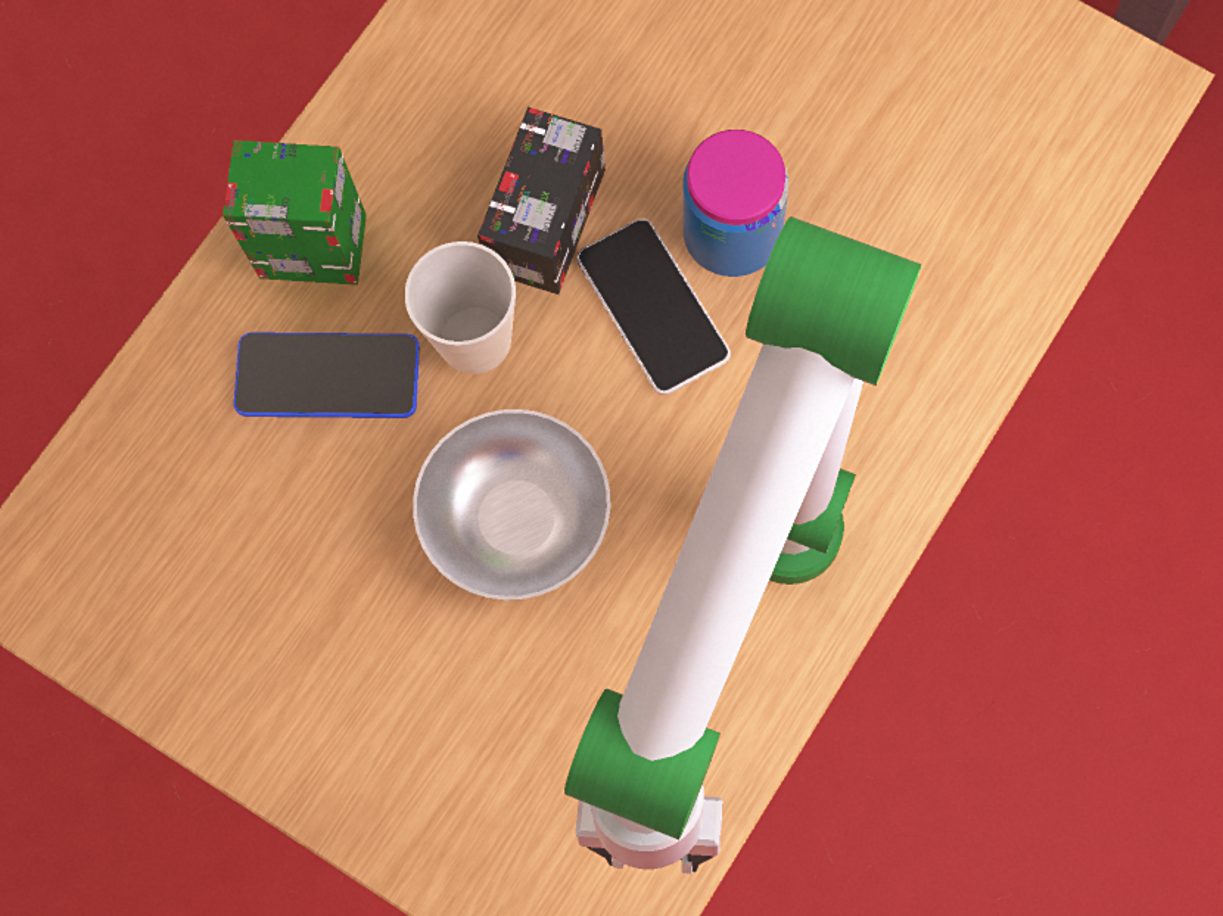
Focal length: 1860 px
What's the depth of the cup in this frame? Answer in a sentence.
I'd estimate 1.57 metres.

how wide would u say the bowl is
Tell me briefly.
The bowl: about 0.16 metres.

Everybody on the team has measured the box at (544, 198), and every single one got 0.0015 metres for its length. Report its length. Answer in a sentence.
Roughly 0.14 metres. The 0.0015 metres figure must have the wrong number or unit.

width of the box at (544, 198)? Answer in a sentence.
It's about 0.08 metres across.

